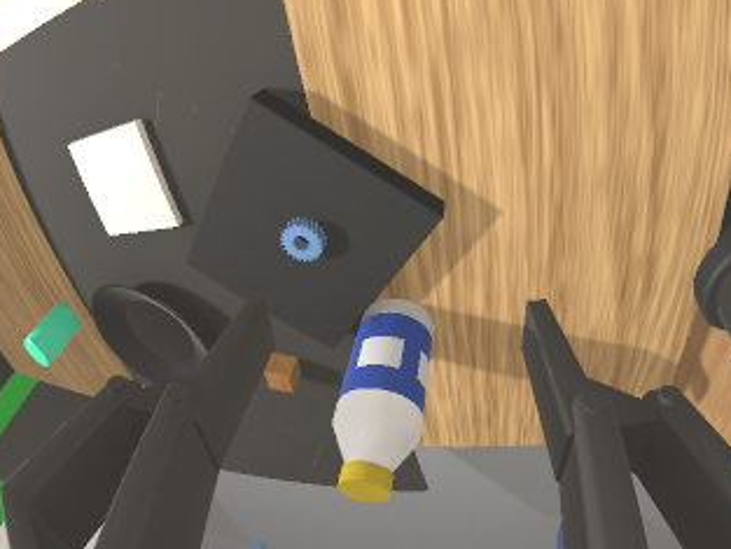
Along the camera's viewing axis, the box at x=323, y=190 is 26 cm out.
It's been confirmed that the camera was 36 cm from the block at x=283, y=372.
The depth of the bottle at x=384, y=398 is 25 cm.
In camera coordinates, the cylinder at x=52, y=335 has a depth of 40 cm.
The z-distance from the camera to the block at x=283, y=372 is 36 cm.
